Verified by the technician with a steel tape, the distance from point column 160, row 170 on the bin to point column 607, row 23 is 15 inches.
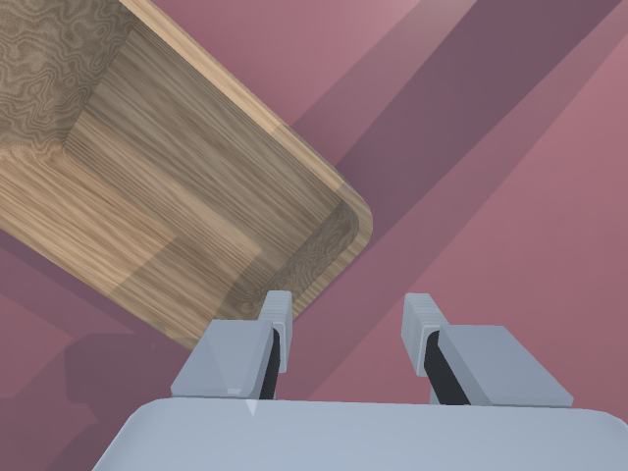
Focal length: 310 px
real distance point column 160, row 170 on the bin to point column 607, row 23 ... 15 inches.
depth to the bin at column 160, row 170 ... 10.5 inches.
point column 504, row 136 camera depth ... 10.4 inches.
